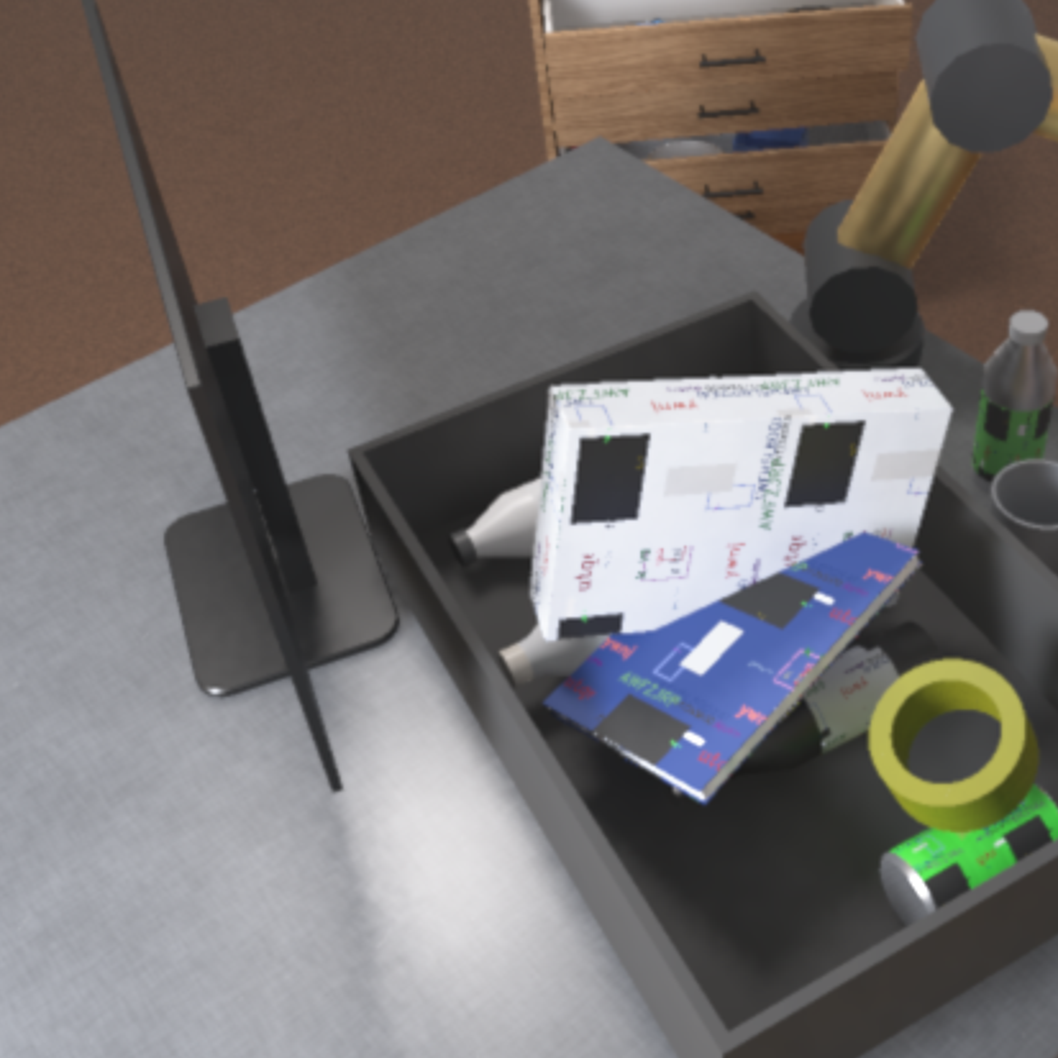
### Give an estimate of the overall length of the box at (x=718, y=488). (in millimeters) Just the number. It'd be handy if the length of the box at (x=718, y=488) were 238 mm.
289

